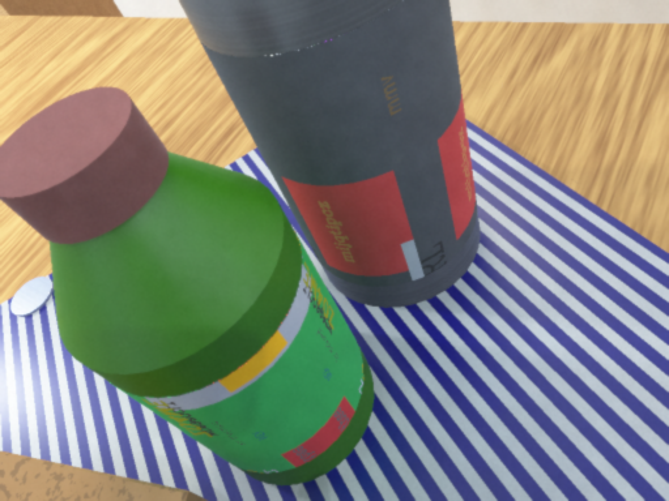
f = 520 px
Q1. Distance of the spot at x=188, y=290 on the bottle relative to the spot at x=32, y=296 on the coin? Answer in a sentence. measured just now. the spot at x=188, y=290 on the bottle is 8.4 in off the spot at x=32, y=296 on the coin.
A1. The Euclidean distance from the spot at x=32, y=296 on the coin to the spot at x=188, y=290 on the bottle measures 8.4 in.

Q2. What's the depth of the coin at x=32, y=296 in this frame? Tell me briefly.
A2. The camera depth at the coin at x=32, y=296 is 10.8 in.

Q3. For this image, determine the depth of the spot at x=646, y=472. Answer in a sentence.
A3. Seen from the camera, the spot at x=646, y=472 lies at a depth of 5.9 in.

